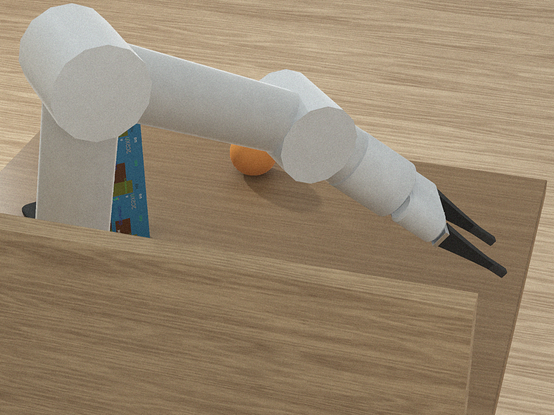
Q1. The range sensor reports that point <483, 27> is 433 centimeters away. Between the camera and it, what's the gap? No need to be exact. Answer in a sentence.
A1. Seen from the camera, point <483, 27> lies at a depth of 433 centimeters.

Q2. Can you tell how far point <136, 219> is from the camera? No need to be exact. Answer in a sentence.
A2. The distance from the camera to point <136, 219> is 165 centimeters.

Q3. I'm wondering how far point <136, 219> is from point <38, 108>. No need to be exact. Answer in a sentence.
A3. In the real scene, point <38, 108> and point <136, 219> are separated by 230 centimeters, point to point.

